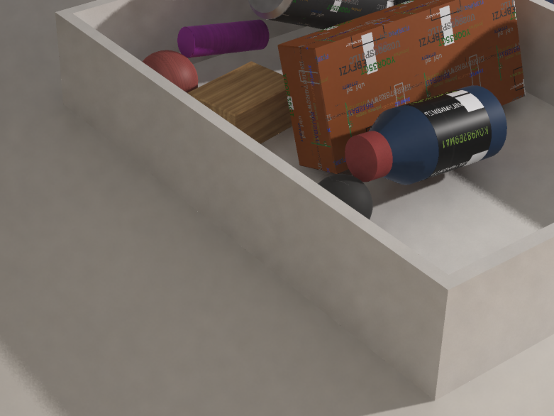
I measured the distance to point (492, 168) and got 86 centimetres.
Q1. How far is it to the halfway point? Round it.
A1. 43 centimetres

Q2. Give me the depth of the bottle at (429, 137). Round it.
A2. approx. 78 centimetres

